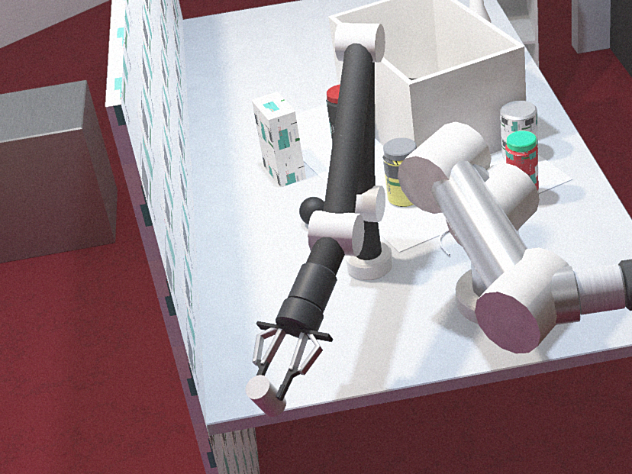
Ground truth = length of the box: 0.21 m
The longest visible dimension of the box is 0.21 m.
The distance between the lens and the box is 2.58 m.
